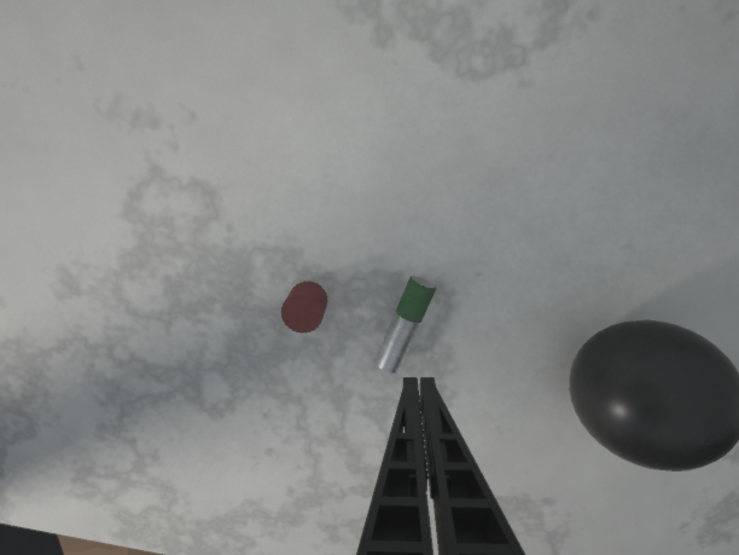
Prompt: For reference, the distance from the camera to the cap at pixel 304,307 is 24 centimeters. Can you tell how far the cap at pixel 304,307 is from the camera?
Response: 24 centimeters

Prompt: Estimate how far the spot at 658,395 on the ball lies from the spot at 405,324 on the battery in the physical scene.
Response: 14 centimeters

